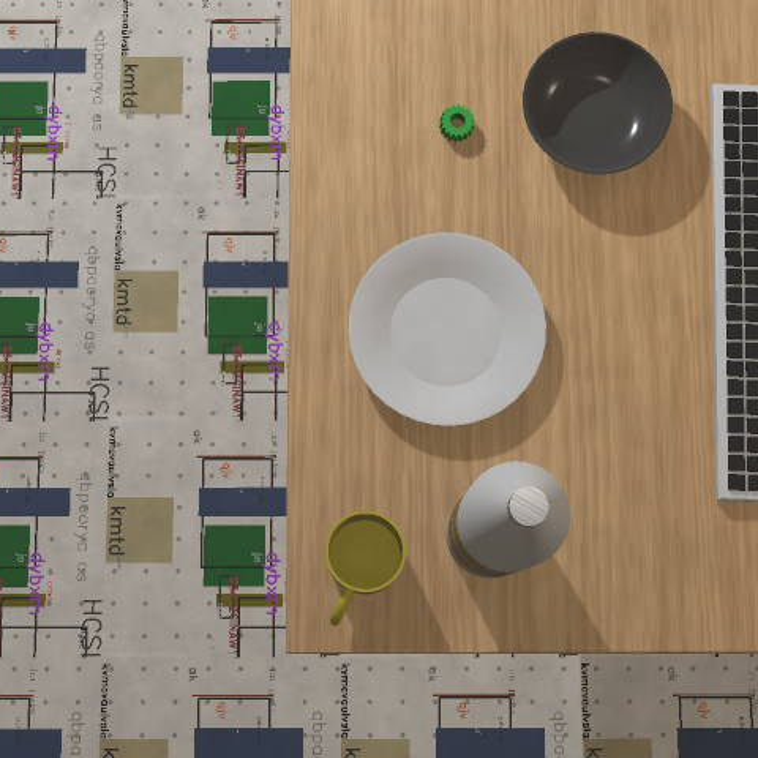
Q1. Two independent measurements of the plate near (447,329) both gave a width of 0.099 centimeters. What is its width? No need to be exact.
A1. 0.099 centimeters can't be right. It looks like about 20 centimeters.

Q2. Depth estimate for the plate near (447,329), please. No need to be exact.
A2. Around 139 centimeters.

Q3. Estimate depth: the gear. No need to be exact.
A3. Around 141 centimeters.

